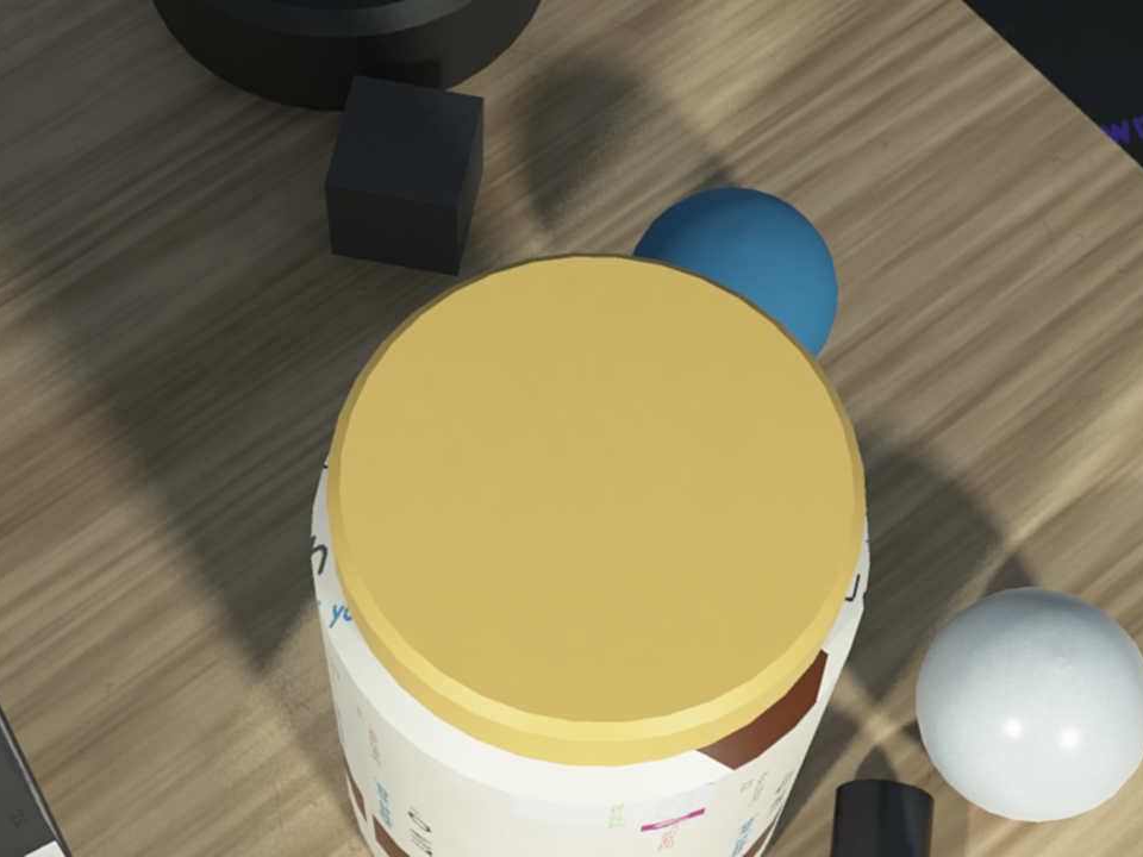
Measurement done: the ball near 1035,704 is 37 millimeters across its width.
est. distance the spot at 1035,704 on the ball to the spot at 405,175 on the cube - 146 millimeters
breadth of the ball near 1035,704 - 37 millimeters
